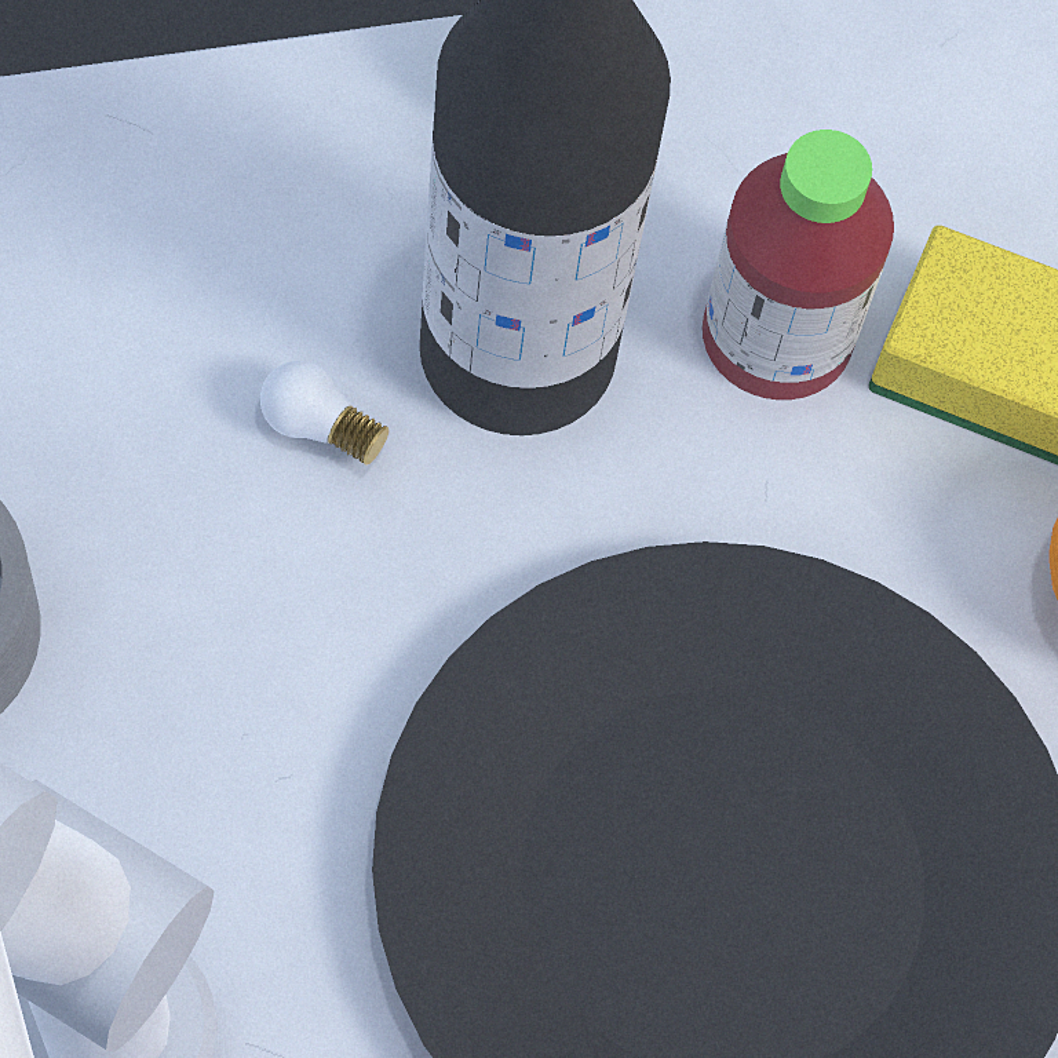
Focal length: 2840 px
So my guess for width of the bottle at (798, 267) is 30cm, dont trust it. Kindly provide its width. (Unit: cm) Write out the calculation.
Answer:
Distance ≈ 101.7 cm
Edges: (724, 239), (876, 289)
Apparent size = √((876 − 724)² + (289 − 239)²) = 160 px
Physical size = distance × apparent size ÷ focal length = 101.7 × 160 ÷ 2840 = 5.7 cm
